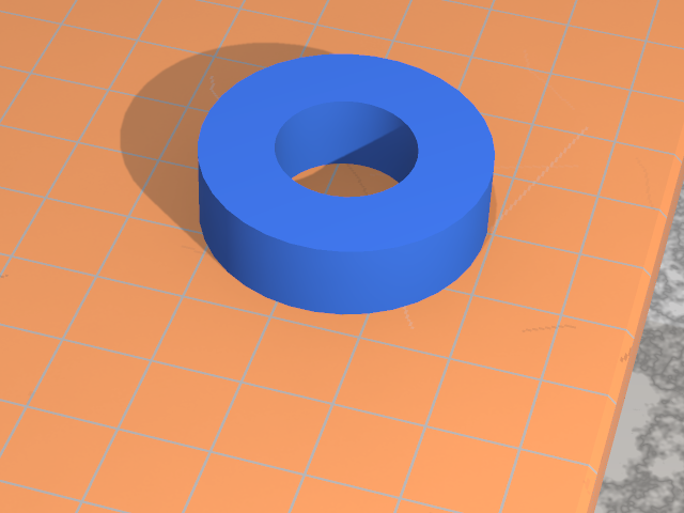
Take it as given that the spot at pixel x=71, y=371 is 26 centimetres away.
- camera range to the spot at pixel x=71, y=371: 26 centimetres
